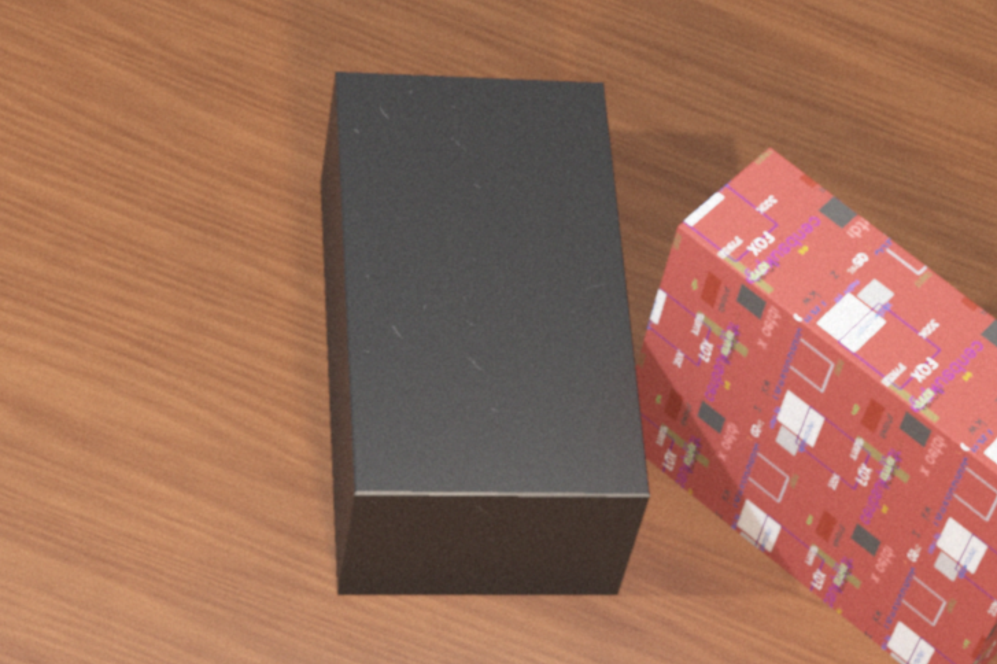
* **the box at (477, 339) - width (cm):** 14
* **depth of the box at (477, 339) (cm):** 129
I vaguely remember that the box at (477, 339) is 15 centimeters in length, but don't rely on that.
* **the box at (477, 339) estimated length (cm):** 24
